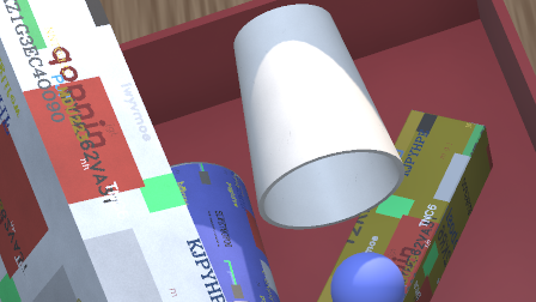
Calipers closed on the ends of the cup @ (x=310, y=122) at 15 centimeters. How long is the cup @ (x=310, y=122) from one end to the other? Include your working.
True size ~ 15.0 cm (given)
There's nothing to calculate: the length is 15.0 cm.
